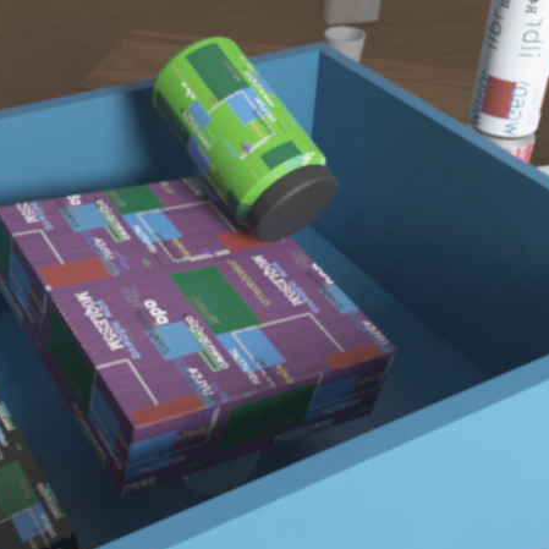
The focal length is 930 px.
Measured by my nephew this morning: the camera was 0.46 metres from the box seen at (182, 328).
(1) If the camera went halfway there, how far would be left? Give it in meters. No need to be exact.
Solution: 0.23 metres
